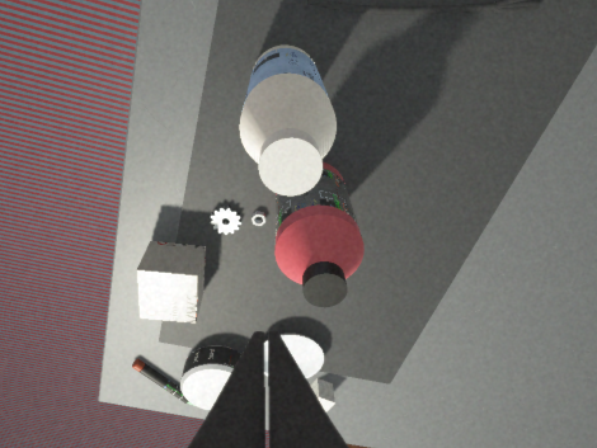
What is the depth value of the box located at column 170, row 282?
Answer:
roughly 39cm
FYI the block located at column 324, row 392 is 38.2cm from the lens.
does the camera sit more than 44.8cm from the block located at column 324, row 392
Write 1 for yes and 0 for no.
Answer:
0
